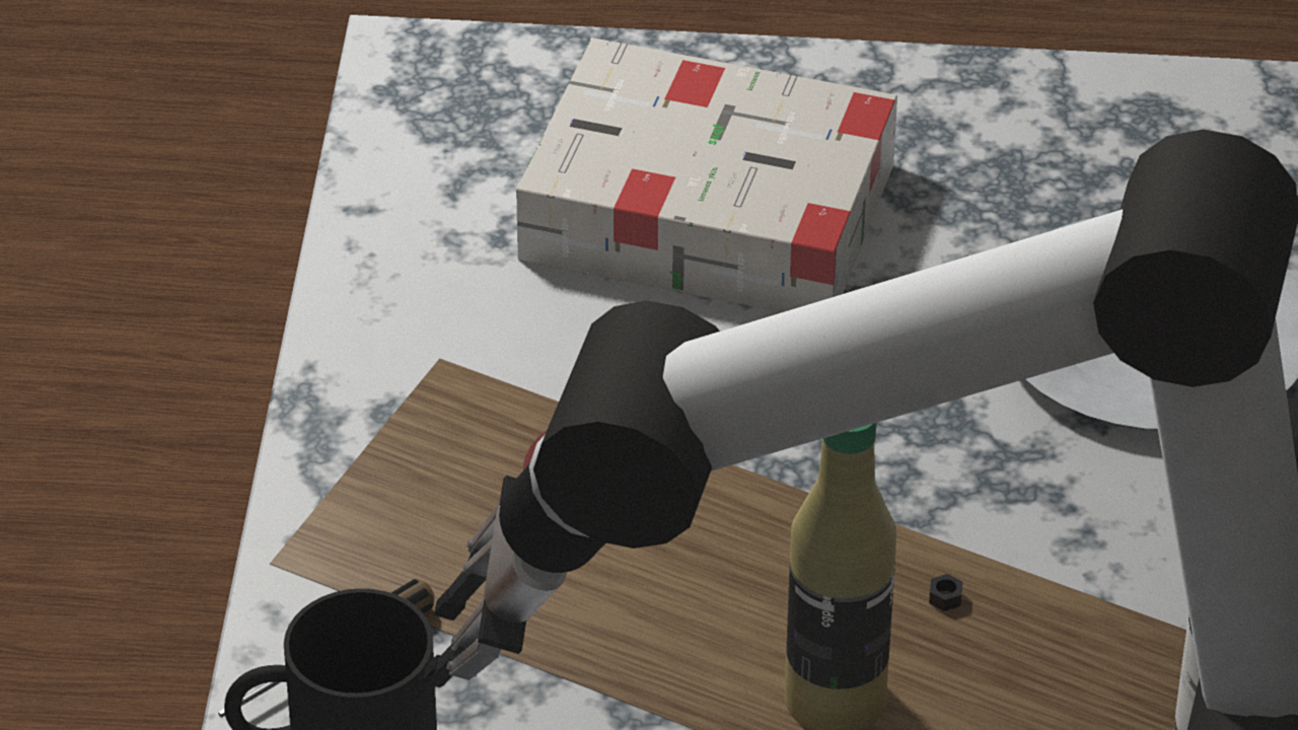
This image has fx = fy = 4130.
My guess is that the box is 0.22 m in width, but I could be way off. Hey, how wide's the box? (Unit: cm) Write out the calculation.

Distance from the camera ~ 271.3 cm
Endpoints: (540, 143), (874, 210)
Size in pixels = sqrt((874 - 540)**2 + (210 - 143)**2) = 341 px
Real size = distance from the camera * size in pixels / focal length = 271.3 * 341 / 4130 = 22.4 cm
